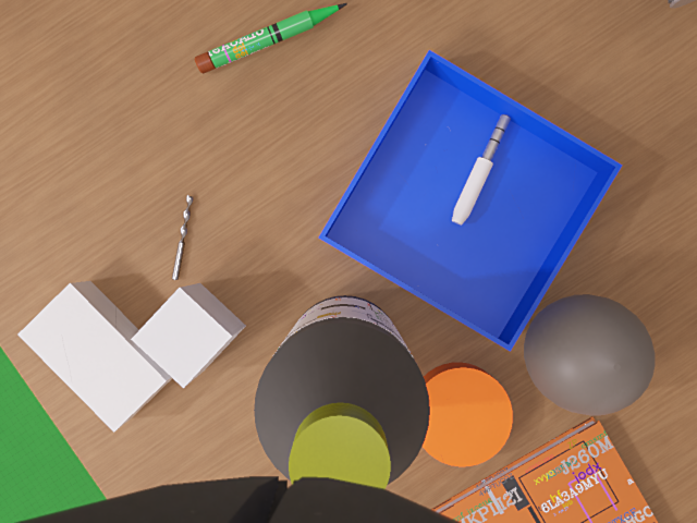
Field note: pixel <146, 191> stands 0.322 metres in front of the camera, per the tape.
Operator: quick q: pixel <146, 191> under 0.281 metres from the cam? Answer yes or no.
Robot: No
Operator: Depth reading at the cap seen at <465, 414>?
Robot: The distance from the camera to the cap seen at <465, 414> is 0.309 metres.
